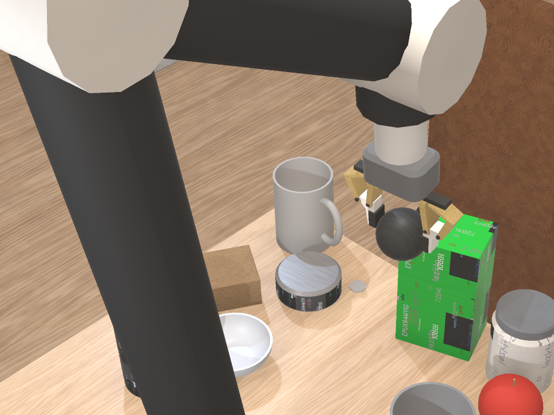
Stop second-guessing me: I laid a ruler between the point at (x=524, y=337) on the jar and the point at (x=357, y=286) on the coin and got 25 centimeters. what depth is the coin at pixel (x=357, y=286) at 121.5 centimeters
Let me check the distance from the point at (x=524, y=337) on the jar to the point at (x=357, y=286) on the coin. 25 centimeters
